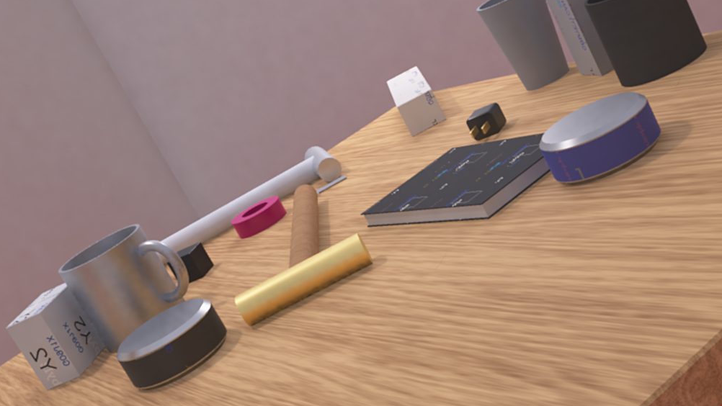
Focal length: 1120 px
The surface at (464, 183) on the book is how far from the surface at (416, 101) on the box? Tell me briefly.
approx 13.2 inches
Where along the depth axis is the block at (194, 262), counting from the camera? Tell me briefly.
Somewhere near 44.1 inches.
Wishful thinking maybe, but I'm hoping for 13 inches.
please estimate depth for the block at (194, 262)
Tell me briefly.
Roughly 44.1 inches.
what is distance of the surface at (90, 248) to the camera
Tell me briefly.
Roughly 42 inches from the viewpoint.
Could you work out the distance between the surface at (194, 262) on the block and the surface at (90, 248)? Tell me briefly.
Around 4.2 inches, point to point.
